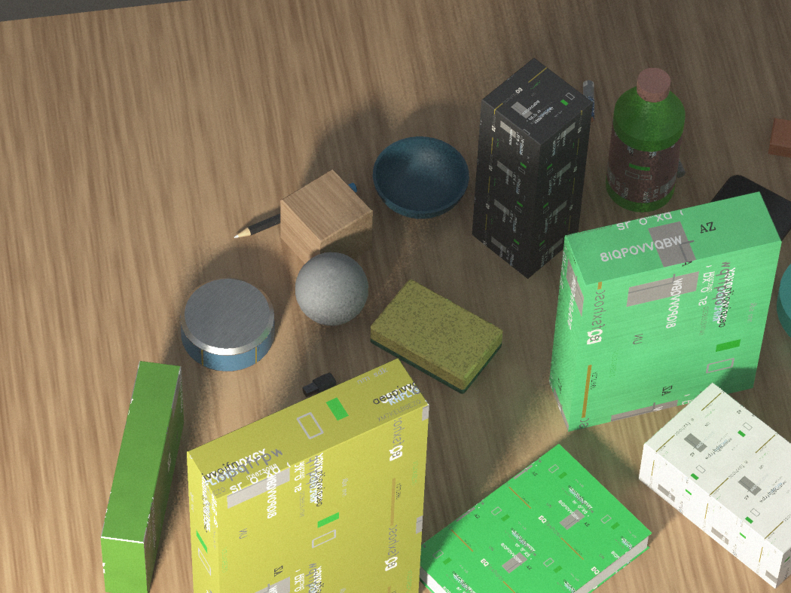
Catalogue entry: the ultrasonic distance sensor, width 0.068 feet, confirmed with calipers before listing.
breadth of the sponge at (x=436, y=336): 0.2 feet
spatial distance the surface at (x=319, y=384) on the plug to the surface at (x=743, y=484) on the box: 1.3 feet
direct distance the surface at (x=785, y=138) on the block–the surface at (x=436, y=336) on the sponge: 1.3 feet
